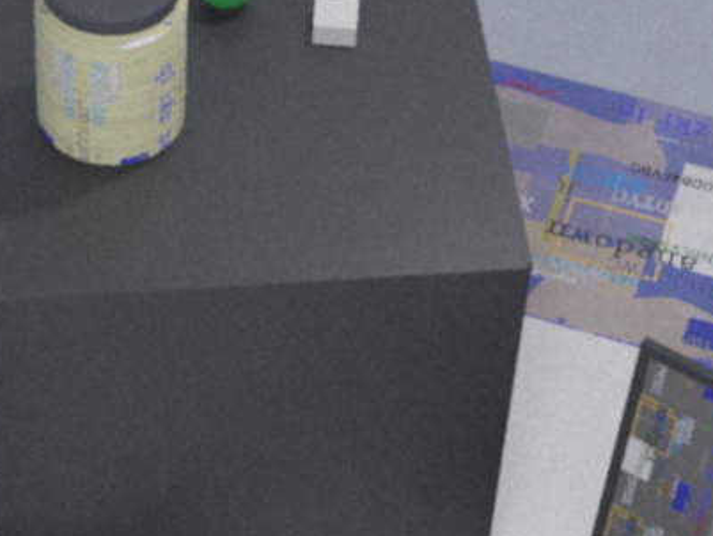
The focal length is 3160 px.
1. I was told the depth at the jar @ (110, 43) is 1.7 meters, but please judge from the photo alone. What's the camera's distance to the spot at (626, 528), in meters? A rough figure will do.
2.1 meters
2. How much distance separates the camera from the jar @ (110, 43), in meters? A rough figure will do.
1.8 meters
